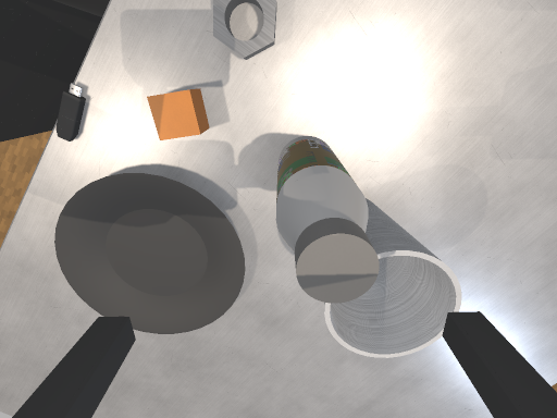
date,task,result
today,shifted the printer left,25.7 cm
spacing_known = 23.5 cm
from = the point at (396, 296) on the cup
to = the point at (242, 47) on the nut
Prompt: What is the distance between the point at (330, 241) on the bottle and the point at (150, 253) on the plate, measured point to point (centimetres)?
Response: 26 cm

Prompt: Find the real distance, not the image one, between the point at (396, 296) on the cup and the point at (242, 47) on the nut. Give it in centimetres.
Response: 23.5 cm

